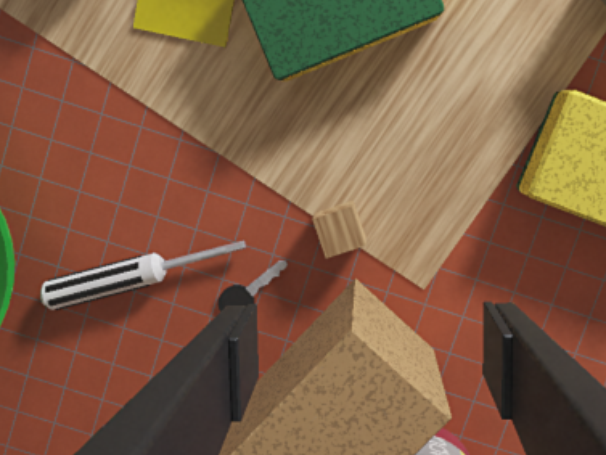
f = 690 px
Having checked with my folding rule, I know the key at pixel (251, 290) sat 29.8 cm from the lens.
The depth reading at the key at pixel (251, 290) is 29.8 cm.
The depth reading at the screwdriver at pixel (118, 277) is 29.1 cm.
